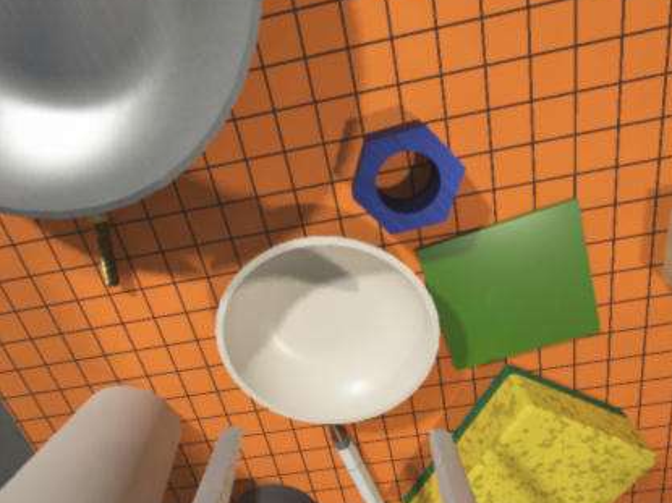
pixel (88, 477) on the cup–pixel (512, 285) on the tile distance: 20.1 cm.
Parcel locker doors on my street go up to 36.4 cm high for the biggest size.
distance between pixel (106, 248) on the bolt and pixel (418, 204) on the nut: 13.9 cm.
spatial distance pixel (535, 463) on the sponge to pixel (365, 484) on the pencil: 9.3 cm.
